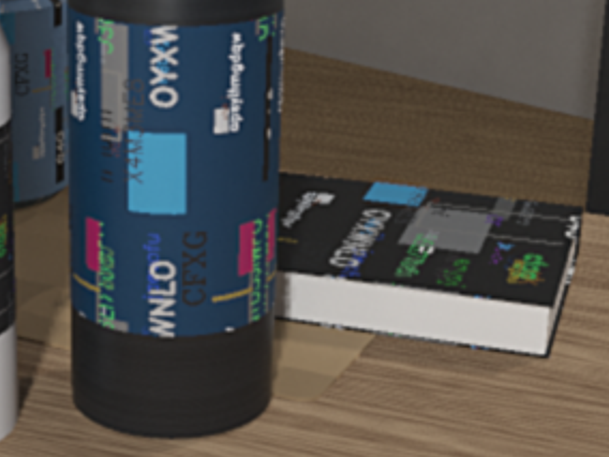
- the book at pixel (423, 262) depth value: 66.1 cm
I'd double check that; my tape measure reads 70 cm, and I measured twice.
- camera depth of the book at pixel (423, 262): 70 cm
